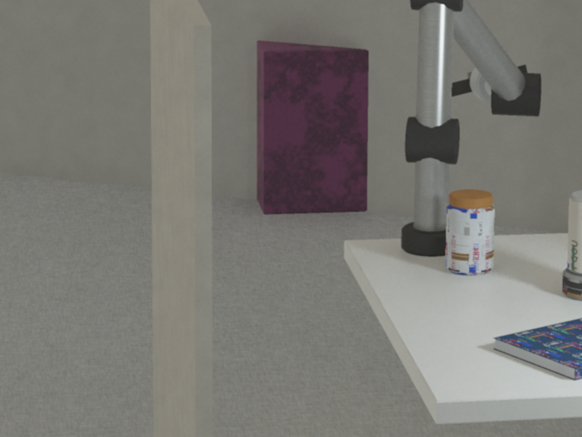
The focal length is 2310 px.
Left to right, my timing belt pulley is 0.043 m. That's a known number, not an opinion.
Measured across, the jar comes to 0.07 m.
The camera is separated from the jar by 3.35 m.
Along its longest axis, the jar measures 0.12 m.
